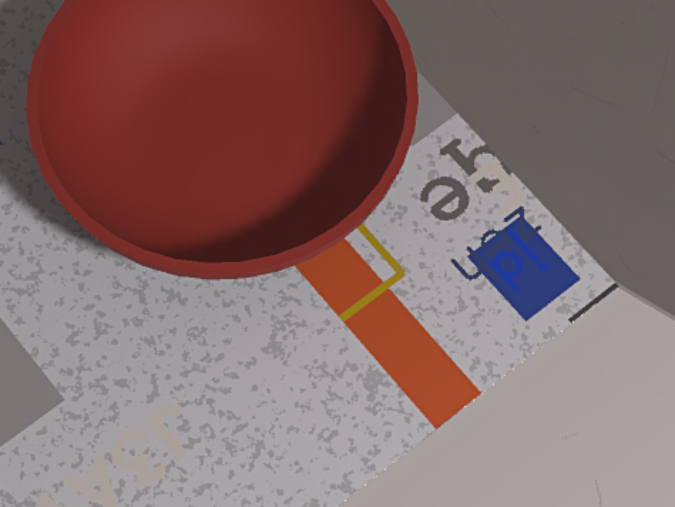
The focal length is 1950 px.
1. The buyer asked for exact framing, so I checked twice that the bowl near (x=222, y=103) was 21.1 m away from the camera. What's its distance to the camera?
I think there's been a mix-up: it looks like 21.1 in, not 21.1 m.
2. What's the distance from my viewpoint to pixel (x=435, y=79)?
63 in.
